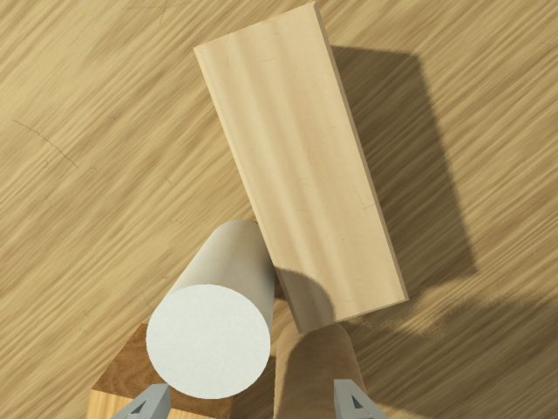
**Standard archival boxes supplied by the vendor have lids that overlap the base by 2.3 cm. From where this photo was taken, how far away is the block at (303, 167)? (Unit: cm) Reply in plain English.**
Seen from the camera, the block at (303, 167) lies at a depth of 9.8 cm.

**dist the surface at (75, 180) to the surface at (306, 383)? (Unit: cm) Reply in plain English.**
The segment joining the surface at (75, 180) and the surface at (306, 383) has a length of 10.7 cm.

